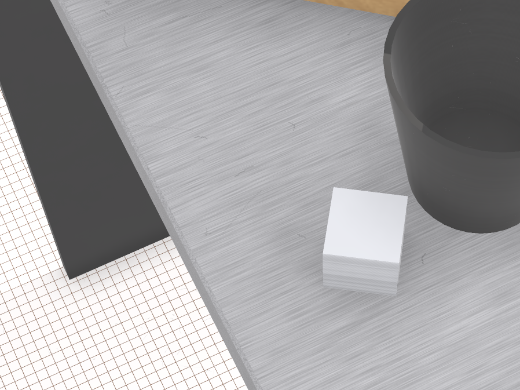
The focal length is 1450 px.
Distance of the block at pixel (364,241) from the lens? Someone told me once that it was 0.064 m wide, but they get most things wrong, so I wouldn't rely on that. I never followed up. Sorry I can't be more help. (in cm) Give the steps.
Physical size ≈ 3.2 cm
Edges: (325, 236), (401, 246)
Size in pixels = √((401 − 325)² + (246 − 236)²) = 77 px
Distance from the camera = focal length × physical size ÷ size in pixels = 1450 × 3.2 ÷ 77 = 60.3 cm
